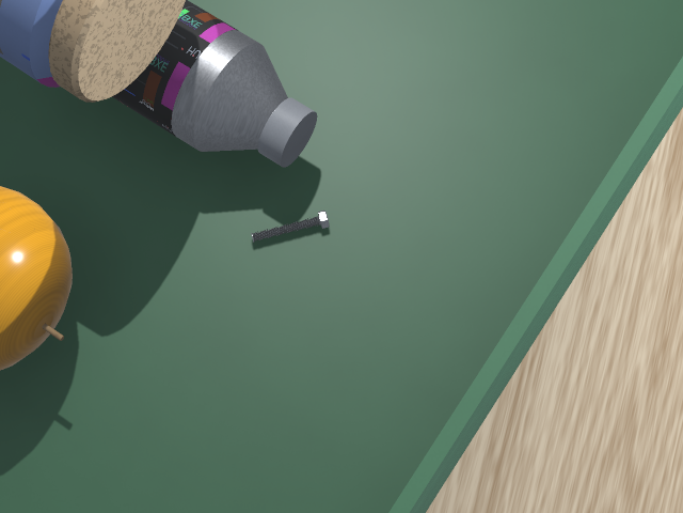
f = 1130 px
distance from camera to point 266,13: 58.6 centimetres.
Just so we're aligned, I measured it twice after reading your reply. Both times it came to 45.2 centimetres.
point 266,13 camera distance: 45.2 centimetres.
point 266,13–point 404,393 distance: 16.3 centimetres.
